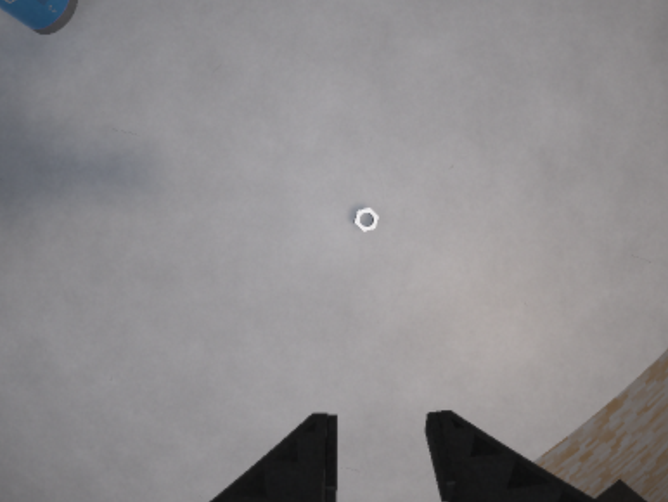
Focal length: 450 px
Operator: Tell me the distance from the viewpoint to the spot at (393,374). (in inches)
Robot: about 14 inches
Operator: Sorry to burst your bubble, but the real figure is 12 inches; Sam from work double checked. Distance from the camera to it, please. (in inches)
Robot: 12 inches
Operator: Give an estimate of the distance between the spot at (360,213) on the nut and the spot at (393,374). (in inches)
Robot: about 4.5 inches
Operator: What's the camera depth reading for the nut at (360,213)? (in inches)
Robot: about 11.3 inches
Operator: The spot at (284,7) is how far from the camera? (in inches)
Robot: about 11 inches
